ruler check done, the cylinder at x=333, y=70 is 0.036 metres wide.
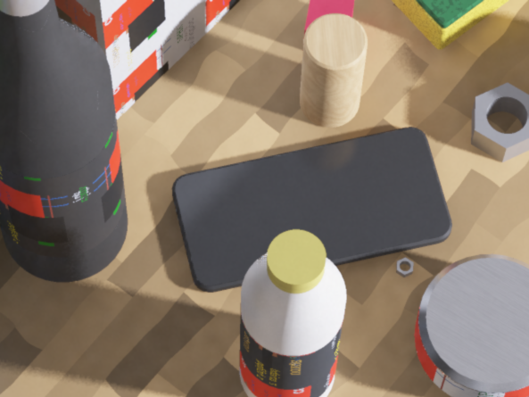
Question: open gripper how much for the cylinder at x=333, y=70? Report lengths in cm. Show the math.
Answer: Physical span = 3.6 cm (your figure)
There's nothing to calculate: the width is 3.6 cm.
